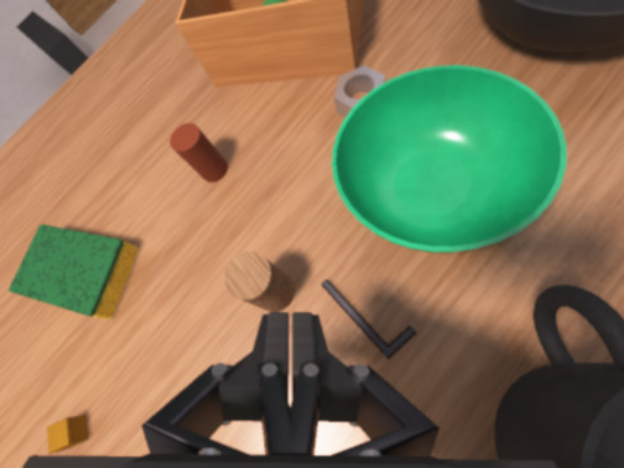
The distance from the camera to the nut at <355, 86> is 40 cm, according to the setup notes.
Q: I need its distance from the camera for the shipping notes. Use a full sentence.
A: The range from the camera to the nut at <355, 86> is 40 cm.
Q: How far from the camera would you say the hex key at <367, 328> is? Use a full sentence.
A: The range from the camera to the hex key at <367, 328> is 30.9 cm.
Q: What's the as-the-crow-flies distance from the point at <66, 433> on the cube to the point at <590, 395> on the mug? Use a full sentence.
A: Between the point at <66, 433> on the cube and the point at <590, 395> on the mug, the distance is 41.7 cm.
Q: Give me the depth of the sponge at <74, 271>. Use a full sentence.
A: The sponge at <74, 271> has a depth from the camera of 37 cm.
